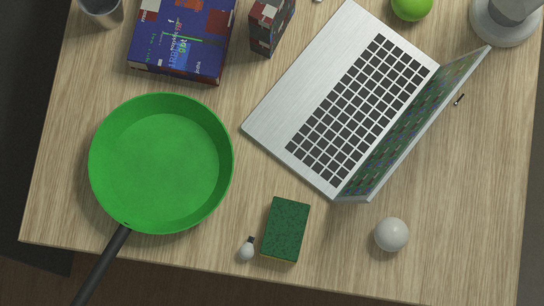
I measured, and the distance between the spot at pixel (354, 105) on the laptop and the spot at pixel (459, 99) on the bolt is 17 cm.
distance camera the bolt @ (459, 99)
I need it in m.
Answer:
1.39 metres
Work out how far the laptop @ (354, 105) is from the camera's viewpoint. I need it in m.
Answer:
1.38 metres
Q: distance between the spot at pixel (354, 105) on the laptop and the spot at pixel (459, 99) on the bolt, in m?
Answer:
0.17 metres
